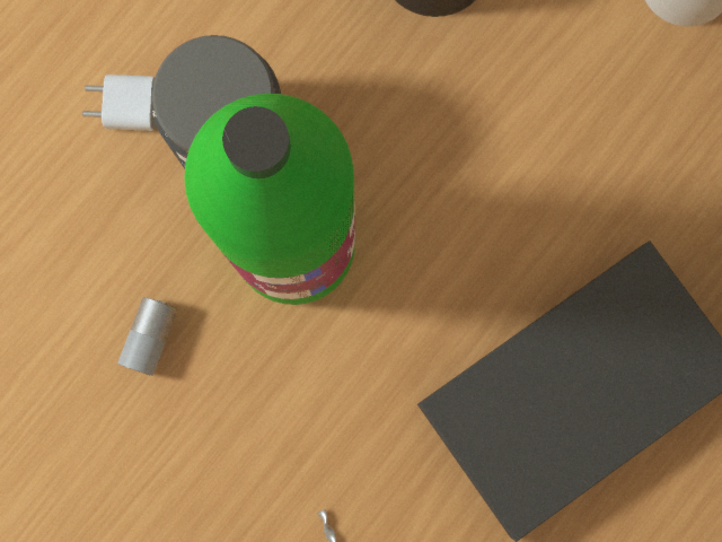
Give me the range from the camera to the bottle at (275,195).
Close to 54.4cm.
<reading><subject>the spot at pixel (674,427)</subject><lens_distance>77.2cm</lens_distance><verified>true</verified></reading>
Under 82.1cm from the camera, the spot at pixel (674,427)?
yes
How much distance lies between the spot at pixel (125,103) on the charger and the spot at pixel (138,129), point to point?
2.1cm
